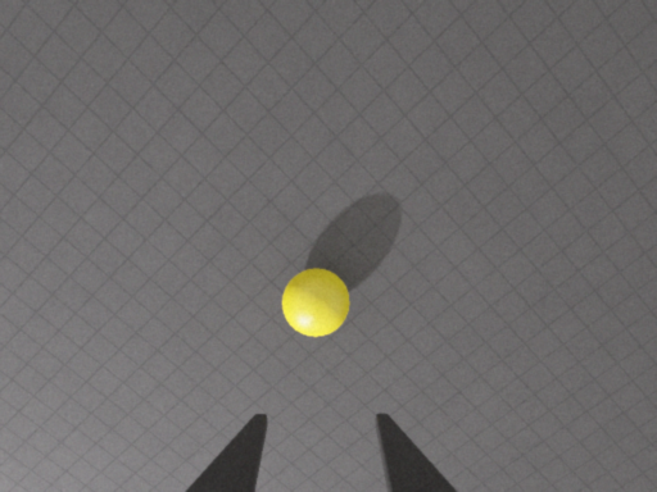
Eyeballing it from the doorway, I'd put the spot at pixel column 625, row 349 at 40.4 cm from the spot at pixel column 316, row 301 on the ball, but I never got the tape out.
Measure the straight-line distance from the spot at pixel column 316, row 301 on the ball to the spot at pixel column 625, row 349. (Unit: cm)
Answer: 23.4 cm.
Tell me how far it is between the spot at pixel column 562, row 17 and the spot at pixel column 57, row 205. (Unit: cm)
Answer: 33.7 cm.
